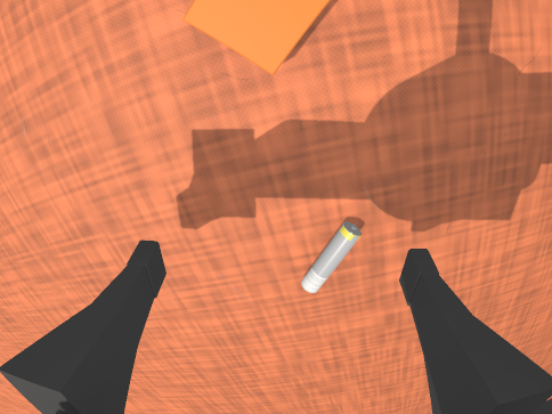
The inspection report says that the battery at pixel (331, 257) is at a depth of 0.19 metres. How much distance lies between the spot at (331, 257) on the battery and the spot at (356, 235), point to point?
Around 0.021 metres
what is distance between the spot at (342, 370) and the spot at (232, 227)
Around 0.188 metres
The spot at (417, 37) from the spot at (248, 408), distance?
Around 0.386 metres
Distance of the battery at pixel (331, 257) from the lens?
0.19 metres
